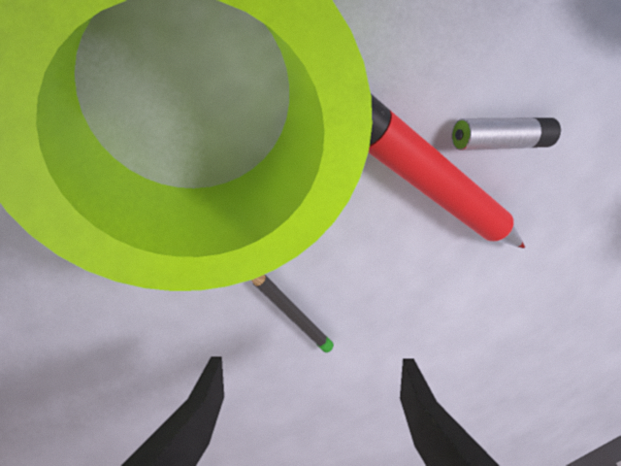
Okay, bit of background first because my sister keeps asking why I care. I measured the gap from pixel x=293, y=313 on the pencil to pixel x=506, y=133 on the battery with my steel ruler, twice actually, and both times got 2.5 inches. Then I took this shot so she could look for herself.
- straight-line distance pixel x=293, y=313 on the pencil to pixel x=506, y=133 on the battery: 2.5 inches
